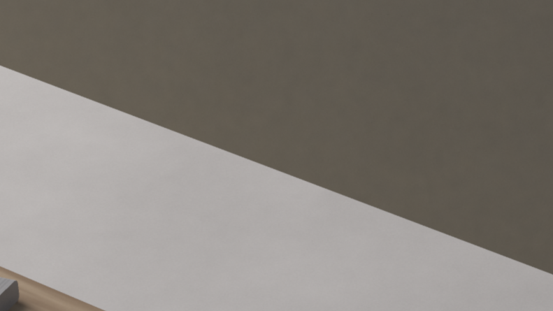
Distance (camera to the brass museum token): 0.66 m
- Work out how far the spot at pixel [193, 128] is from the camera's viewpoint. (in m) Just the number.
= 1.156
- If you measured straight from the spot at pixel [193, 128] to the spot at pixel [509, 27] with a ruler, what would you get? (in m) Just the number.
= 0.264
